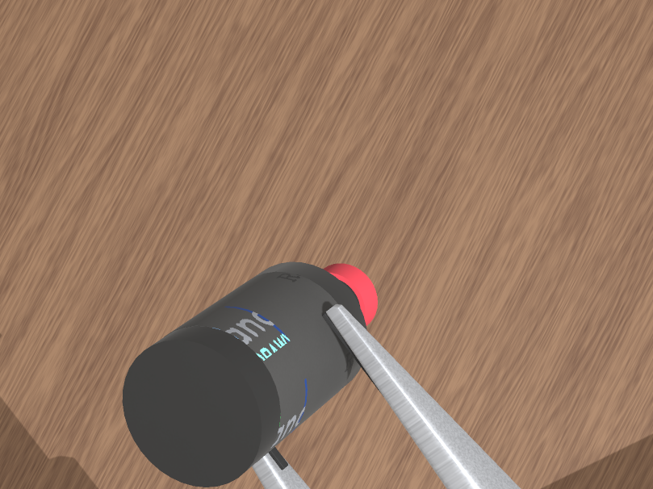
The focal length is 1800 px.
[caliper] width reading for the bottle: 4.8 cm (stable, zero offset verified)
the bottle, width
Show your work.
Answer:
True size ≈ 4.8 cm (from the question)
No estimate is needed, so the answer is 4.8 cm.
